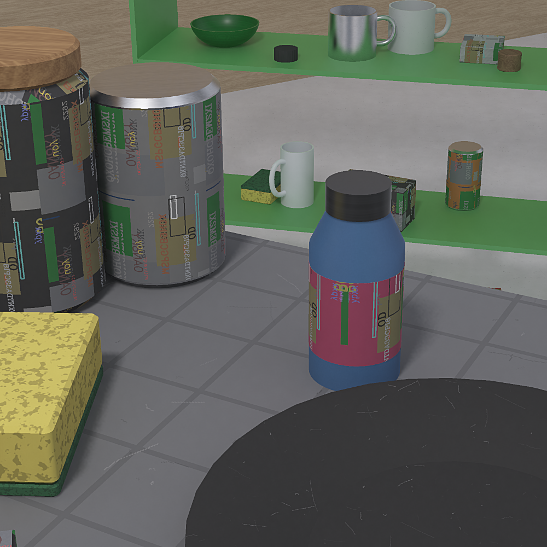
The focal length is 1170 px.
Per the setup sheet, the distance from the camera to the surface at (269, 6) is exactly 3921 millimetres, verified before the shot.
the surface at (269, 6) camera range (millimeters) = 3921
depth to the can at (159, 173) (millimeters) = 618
